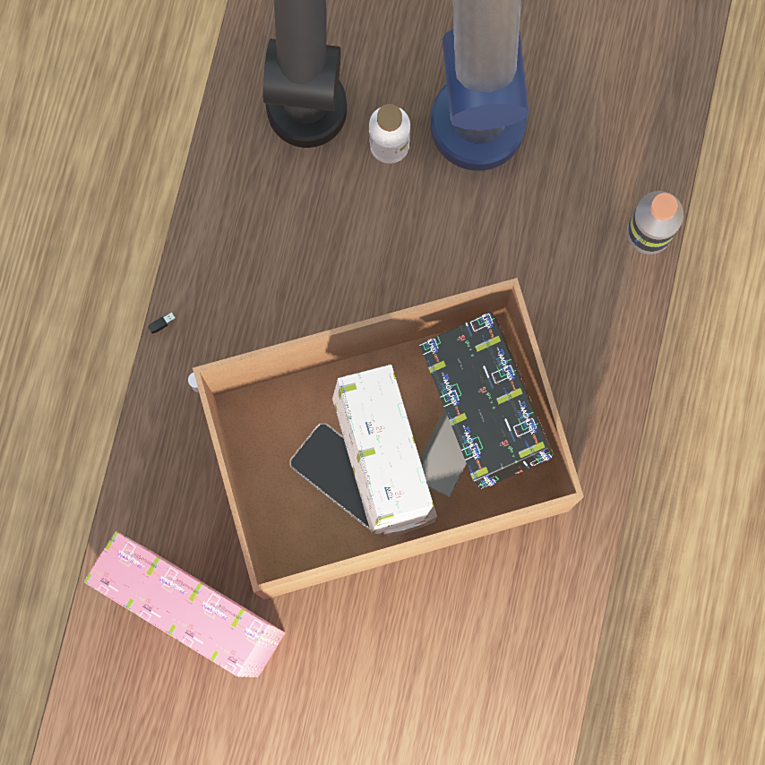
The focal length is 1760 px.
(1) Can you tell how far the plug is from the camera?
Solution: 7 feet
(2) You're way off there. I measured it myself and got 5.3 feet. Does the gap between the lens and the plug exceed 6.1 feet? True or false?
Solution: False
